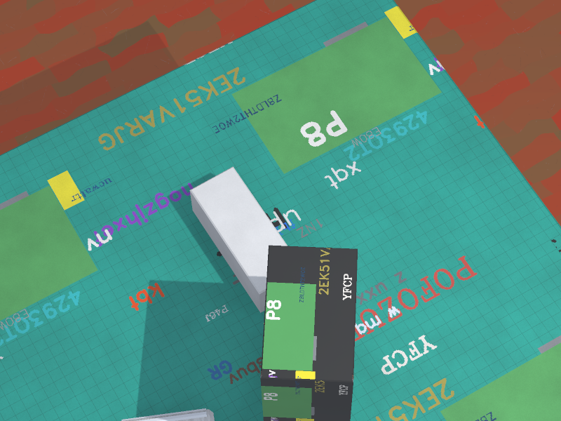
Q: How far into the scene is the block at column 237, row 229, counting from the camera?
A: 1187 mm
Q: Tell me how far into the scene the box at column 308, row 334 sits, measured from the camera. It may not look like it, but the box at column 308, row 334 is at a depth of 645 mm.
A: 645 mm
